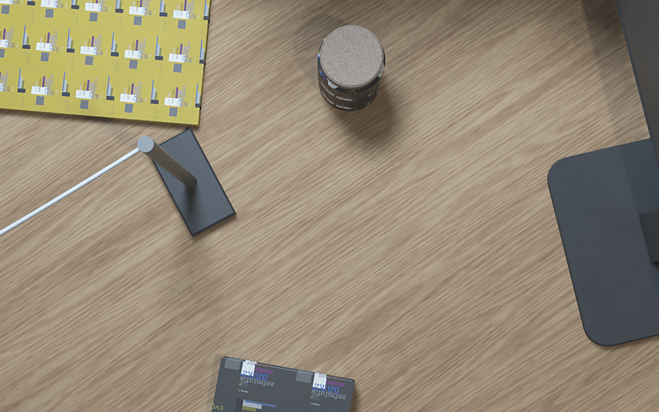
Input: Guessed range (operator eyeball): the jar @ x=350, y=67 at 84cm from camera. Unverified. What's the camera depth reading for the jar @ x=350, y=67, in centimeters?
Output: 113
